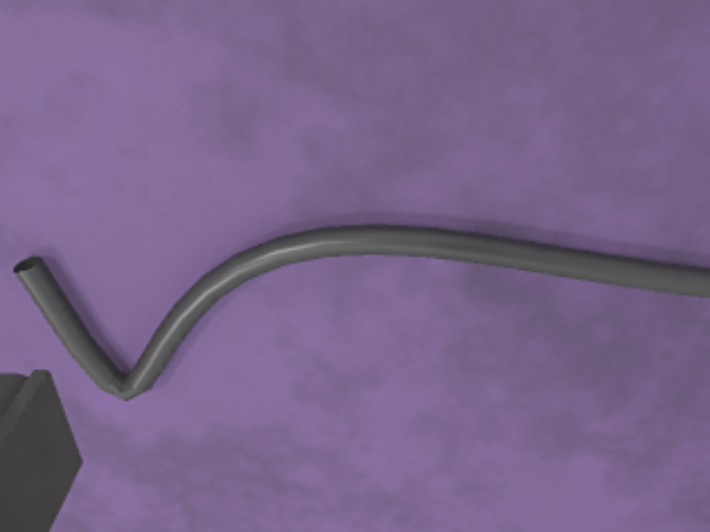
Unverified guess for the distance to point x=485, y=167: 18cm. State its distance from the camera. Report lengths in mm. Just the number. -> 153
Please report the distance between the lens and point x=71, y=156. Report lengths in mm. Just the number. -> 162
